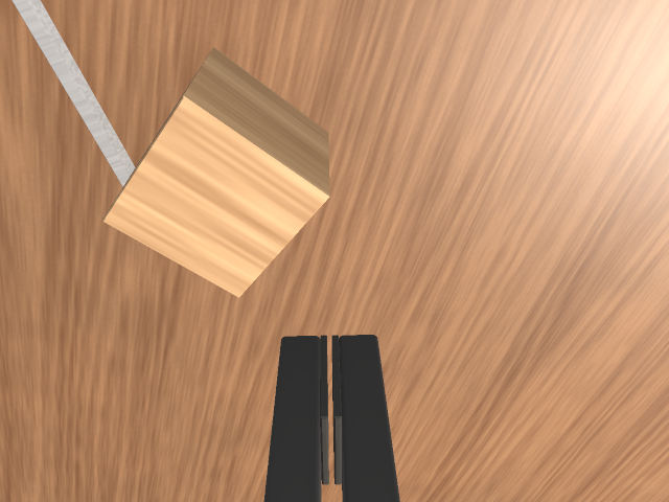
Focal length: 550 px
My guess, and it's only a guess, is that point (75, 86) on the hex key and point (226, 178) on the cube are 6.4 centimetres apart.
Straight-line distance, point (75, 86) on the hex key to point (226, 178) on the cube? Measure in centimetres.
5.4
